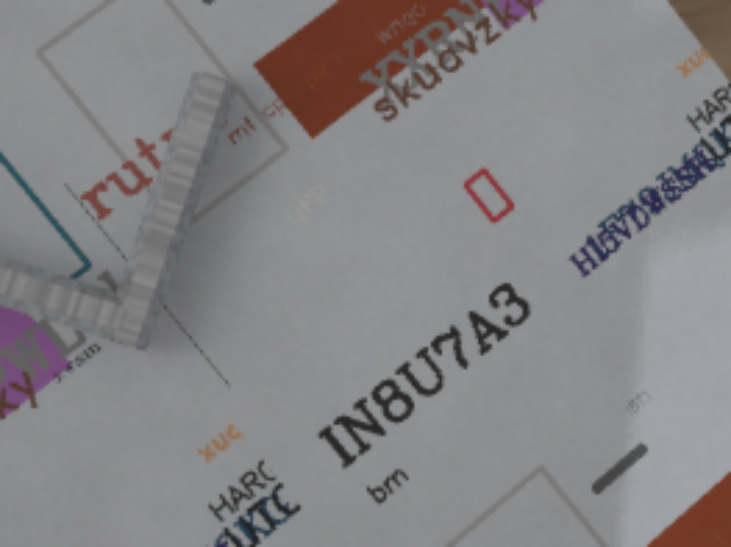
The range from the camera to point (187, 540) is 0.154 m.
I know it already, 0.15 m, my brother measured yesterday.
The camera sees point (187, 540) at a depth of 0.15 m.
